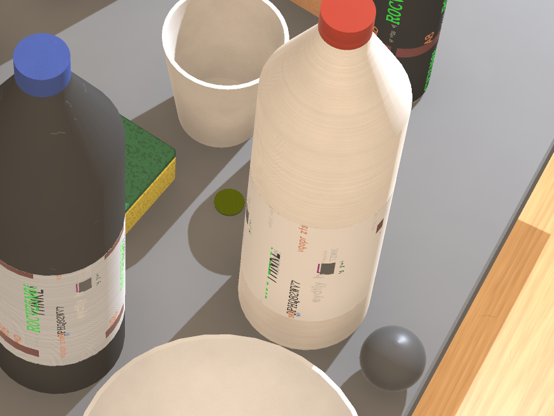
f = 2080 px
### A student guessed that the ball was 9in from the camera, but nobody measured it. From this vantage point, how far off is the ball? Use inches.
Roughly 51.8in from the viewpoint.

